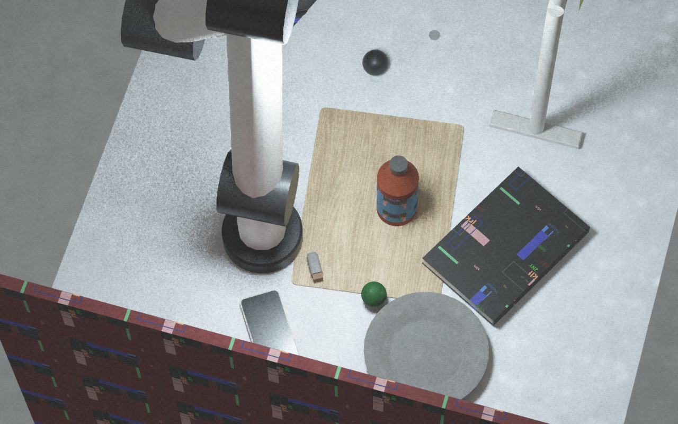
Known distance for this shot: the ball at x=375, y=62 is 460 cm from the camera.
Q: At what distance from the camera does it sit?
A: 460 cm
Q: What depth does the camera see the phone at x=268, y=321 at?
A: About 439 cm
